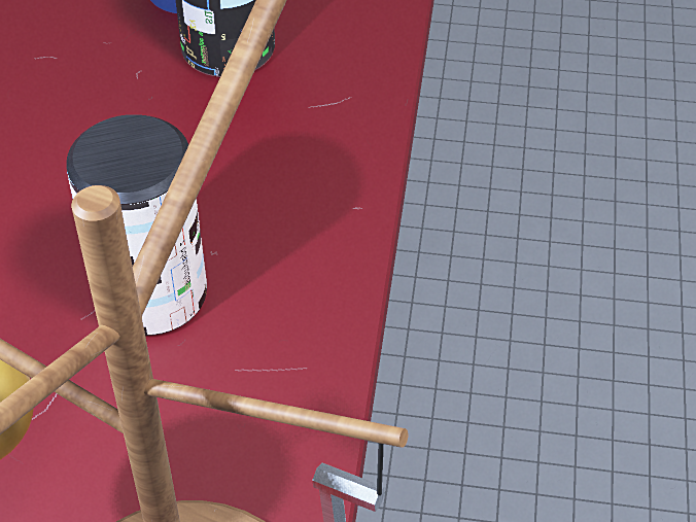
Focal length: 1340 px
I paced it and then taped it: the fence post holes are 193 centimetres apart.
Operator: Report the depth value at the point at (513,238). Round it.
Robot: 169 centimetres.
